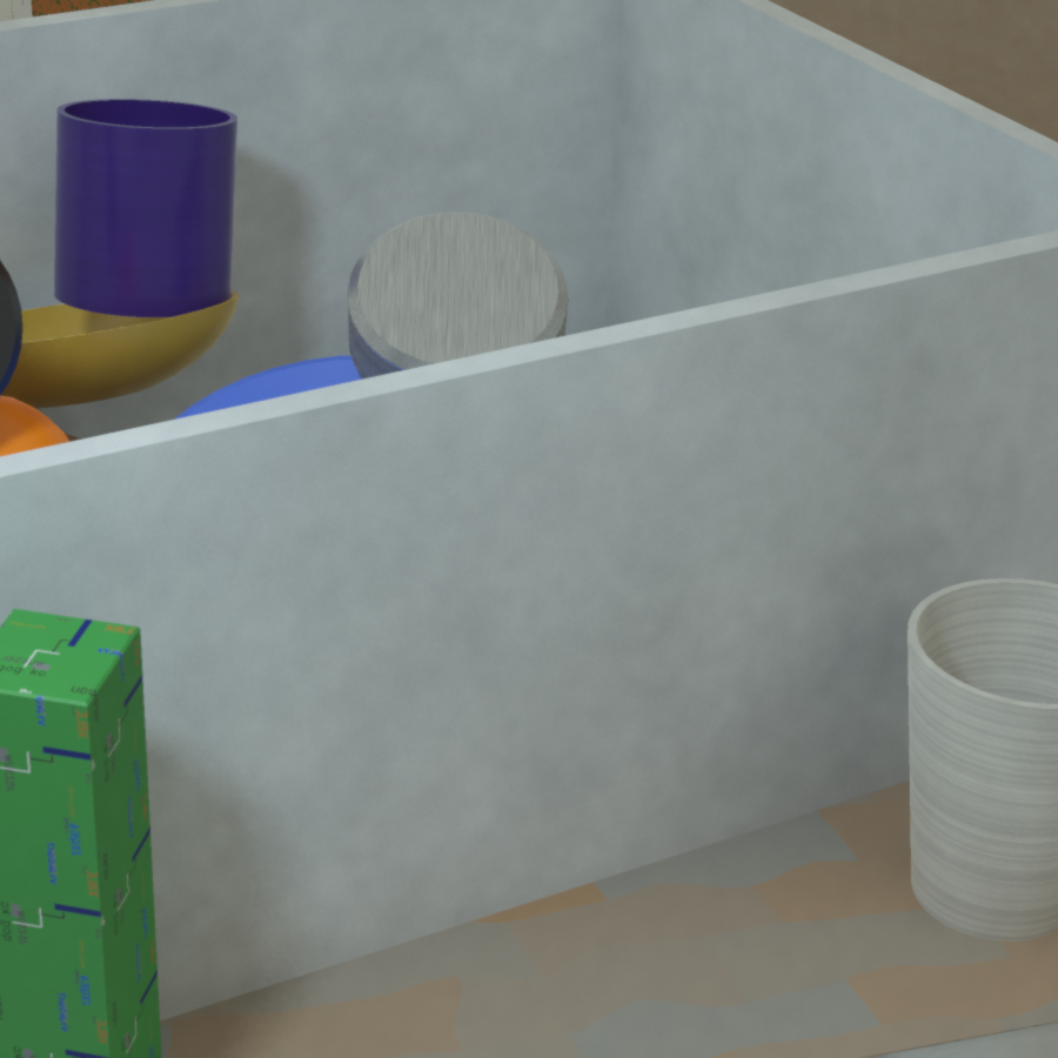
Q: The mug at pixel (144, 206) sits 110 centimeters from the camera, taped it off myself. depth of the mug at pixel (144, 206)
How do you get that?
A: Distance = 110.0 cm (as stated)
There's nothing to calculate: the depth is 110.0 cm.
